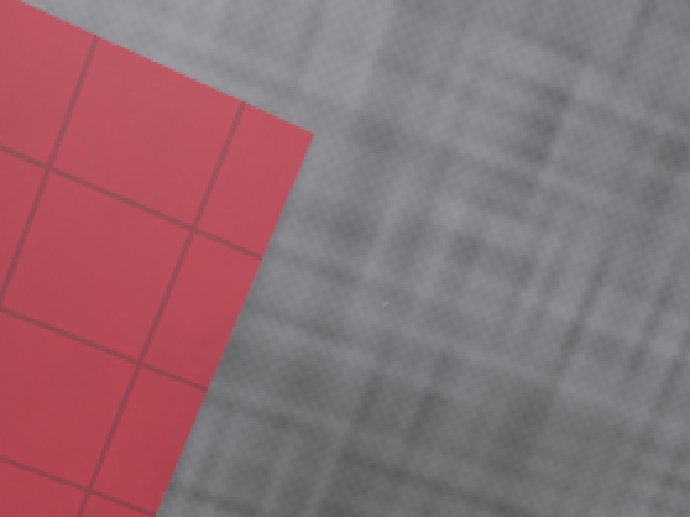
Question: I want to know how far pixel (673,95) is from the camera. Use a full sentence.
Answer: Pixel (673,95) has a depth from the camera of 19.5 centimetres.

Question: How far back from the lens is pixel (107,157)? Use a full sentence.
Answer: Measured from the camera, pixel (107,157) is 19 centimetres away.

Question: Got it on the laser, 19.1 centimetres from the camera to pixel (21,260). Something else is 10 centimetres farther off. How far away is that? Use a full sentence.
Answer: It works out to 29.1 centimetres.

